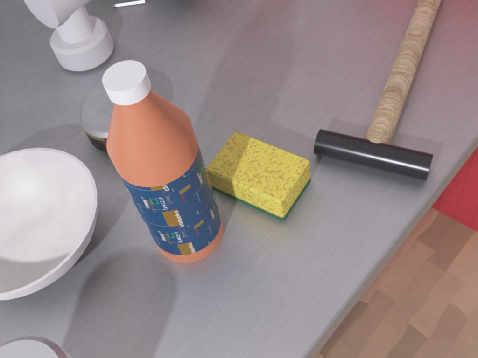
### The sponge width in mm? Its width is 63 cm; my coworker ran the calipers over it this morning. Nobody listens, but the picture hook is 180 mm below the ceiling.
That 63 cm doesn't fit this picture. I'd estimate 63 mm.

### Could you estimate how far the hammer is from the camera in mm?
About 551 mm

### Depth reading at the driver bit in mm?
About 761 mm

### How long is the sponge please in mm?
About 91 mm

